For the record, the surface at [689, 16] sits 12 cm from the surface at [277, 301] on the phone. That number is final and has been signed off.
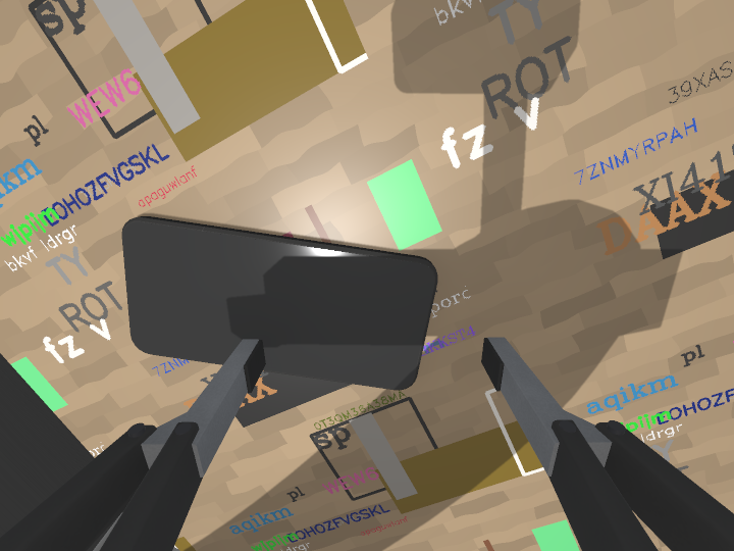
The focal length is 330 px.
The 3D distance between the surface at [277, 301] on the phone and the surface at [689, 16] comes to 12 cm.
